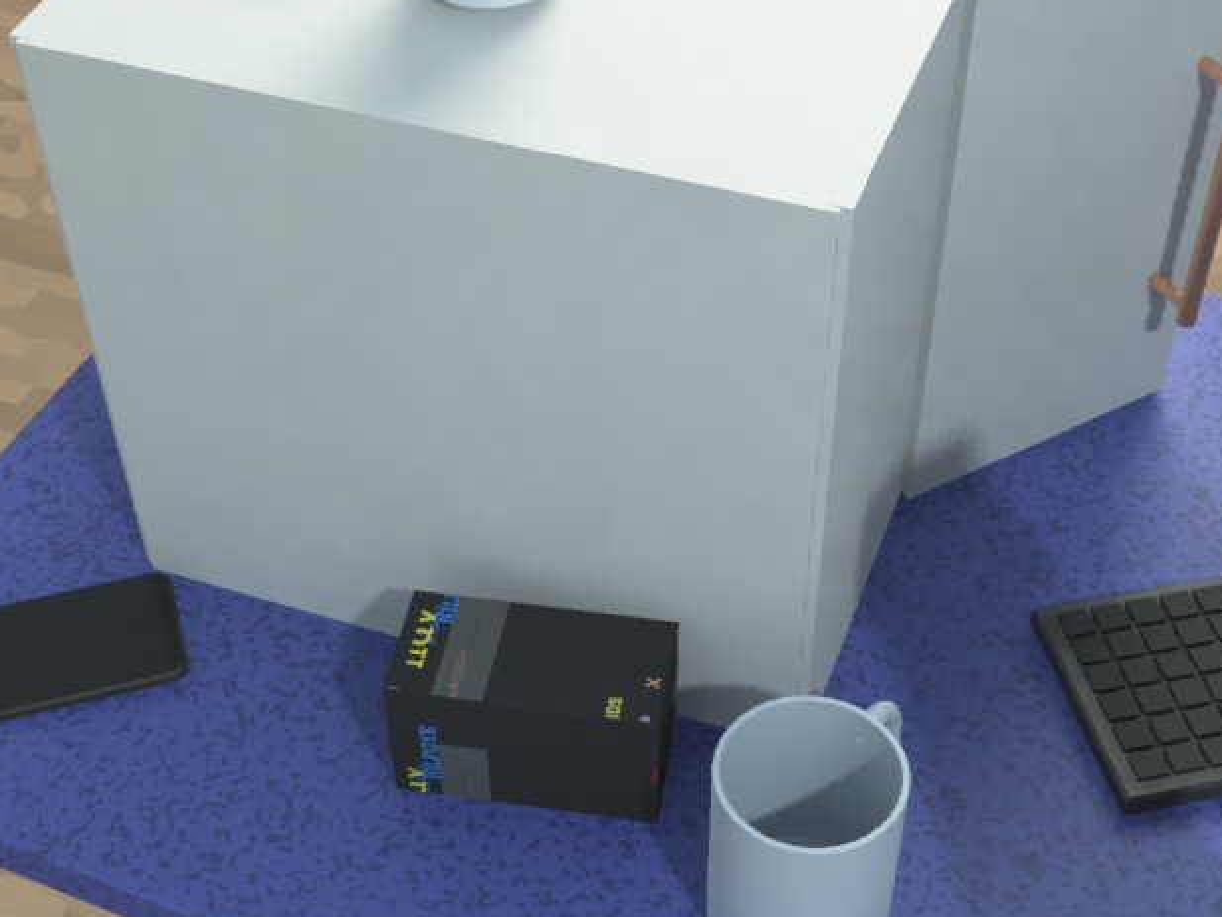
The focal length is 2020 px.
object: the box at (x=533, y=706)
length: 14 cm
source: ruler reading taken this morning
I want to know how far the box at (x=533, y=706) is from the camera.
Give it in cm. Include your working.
Physical span = 14.0 cm (given)
Opposite edges: (383, 687), (676, 723)
Apparent span = sqrt((676 - 383)**2 + (723 - 687)**2) = 295 px
Distance = focal length * physical span / apparent span = 2020 * 14.0 / 295 = 95.9 cm
